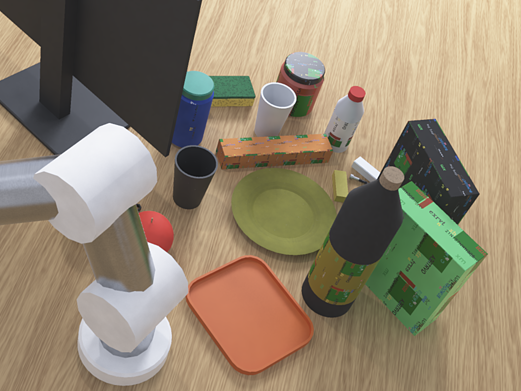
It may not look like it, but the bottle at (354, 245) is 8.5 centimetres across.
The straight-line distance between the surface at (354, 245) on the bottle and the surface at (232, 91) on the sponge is 51 centimetres.
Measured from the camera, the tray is 124 centimetres away.
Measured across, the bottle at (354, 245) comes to 8.5 centimetres.
